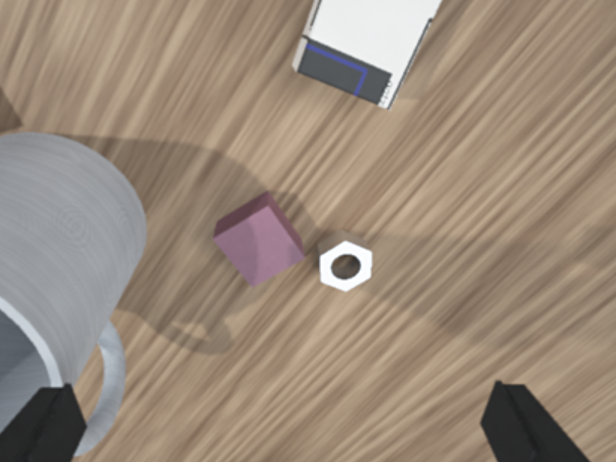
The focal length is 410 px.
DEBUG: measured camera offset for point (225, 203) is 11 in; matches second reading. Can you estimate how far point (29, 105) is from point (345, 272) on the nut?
9 in.
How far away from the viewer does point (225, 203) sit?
11 in.
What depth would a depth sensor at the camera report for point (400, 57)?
8.3 in.
